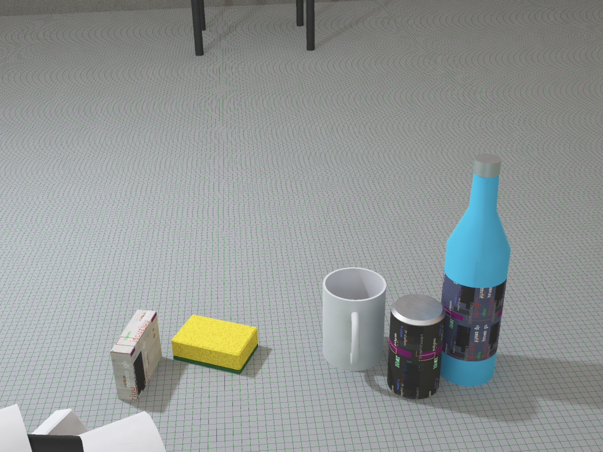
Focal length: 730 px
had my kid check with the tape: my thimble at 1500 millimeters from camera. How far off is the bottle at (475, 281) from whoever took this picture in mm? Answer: around 873 millimeters
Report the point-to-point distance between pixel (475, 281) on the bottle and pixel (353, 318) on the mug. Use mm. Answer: around 156 millimeters
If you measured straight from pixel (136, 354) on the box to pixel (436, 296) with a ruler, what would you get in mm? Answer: around 476 millimeters
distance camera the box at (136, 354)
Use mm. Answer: around 909 millimeters
